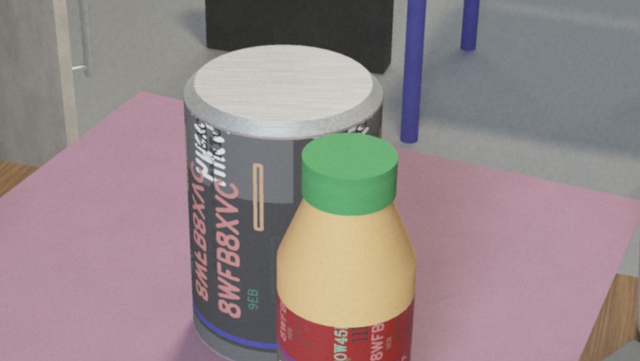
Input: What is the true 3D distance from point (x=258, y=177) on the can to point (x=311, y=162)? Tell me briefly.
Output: Estimated: 60 millimetres.
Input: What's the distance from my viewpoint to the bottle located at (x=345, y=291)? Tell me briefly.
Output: It's roughly 388 millimetres from the lens.
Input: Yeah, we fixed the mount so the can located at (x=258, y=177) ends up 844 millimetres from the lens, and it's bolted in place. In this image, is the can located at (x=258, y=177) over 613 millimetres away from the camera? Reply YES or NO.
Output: YES.
